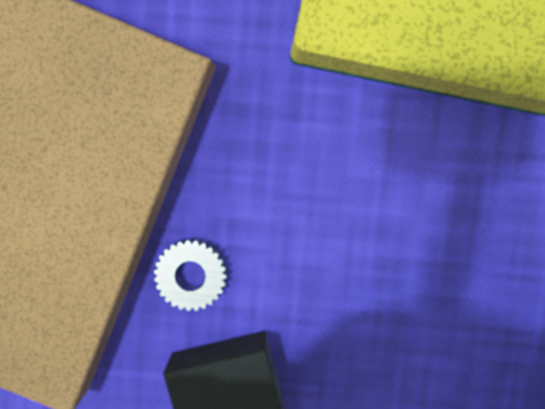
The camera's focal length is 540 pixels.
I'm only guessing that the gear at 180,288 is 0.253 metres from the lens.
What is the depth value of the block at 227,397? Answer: 0.197 metres
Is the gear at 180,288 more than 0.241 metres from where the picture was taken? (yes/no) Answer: no
